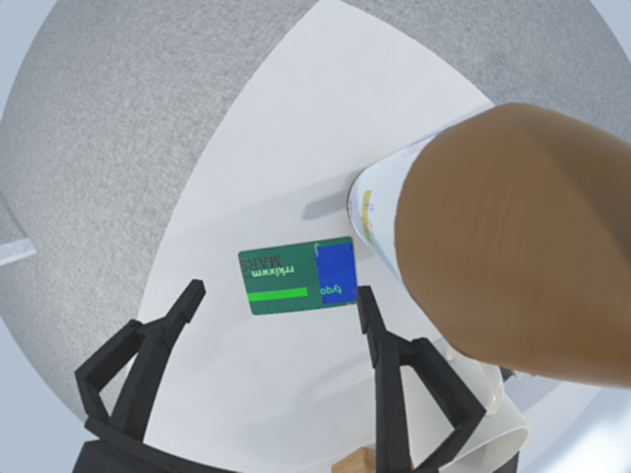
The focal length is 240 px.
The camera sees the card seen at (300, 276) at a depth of 18 centimetres.
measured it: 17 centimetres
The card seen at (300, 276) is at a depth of 17 centimetres.
